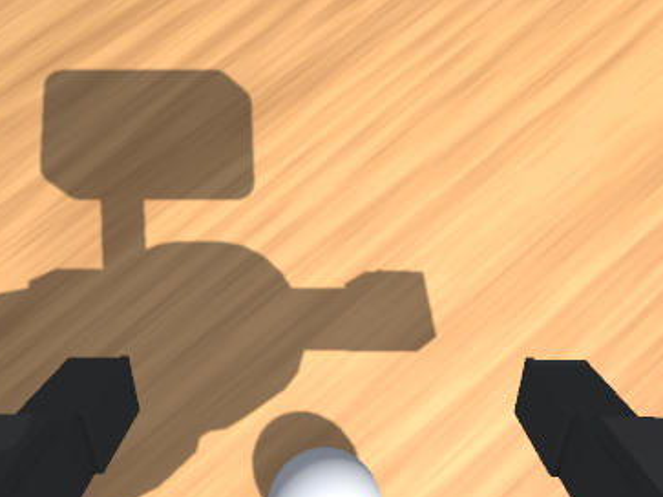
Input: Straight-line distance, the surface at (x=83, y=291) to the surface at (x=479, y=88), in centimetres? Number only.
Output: 18.3
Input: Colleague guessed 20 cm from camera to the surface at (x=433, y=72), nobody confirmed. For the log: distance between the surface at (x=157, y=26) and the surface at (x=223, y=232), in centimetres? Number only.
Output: 10.1
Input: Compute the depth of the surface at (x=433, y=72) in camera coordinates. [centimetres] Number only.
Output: 19.4
